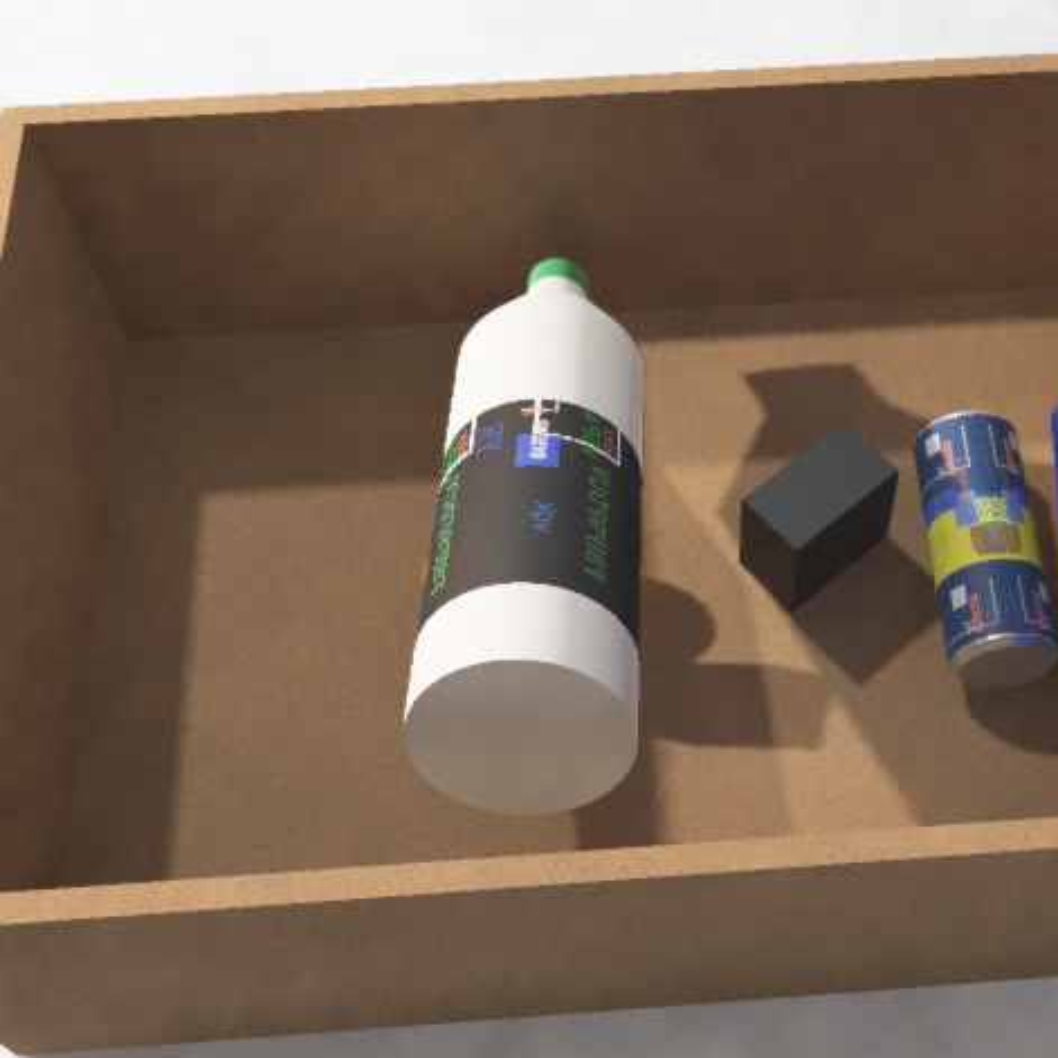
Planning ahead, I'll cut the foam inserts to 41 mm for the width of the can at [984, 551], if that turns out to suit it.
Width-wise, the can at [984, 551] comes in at 52 mm.
